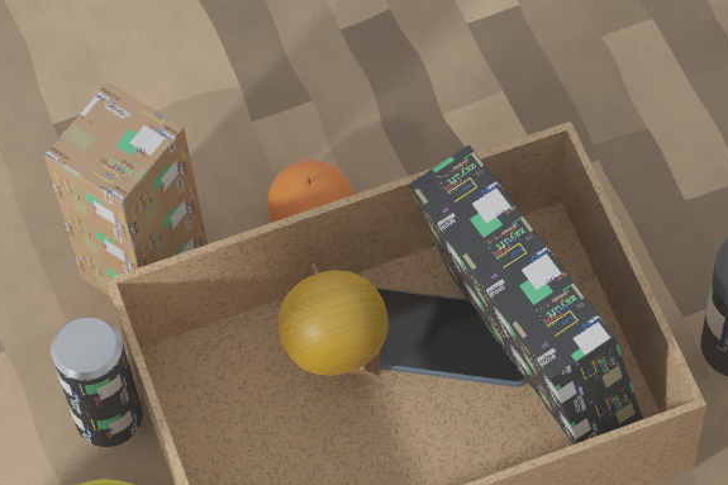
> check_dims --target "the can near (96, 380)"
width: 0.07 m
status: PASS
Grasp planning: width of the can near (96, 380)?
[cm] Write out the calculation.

Physical size ≈ 7.0 cm (from the question)
So the width is 7.0 cm.
